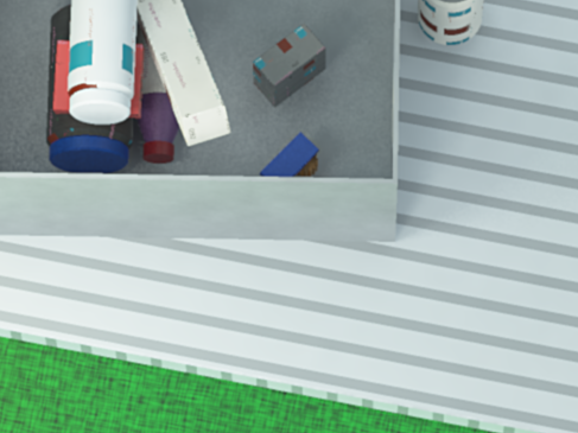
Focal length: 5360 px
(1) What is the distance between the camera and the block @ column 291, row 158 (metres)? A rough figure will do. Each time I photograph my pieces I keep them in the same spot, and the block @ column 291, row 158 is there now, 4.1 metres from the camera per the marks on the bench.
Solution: 4.1
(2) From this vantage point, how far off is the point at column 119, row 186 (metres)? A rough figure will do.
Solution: 4
